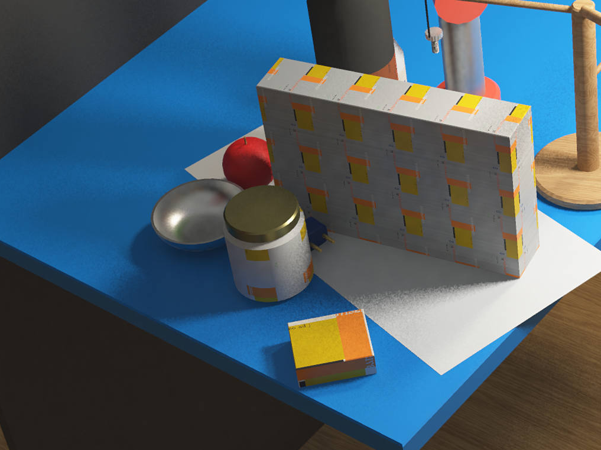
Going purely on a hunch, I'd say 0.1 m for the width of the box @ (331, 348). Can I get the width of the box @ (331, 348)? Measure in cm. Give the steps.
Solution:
Distance from the camera ≈ 173.9 cm
Endpoints: (293, 355), (370, 340)
Apparent size = √((370 - 293)² + (355 - 340)²) = 78 px
Focal length ≈ 1710 px
True size = distance from the camera · apparent size / focal length = 173.9 · 78 / 1710 = 7.9 cm
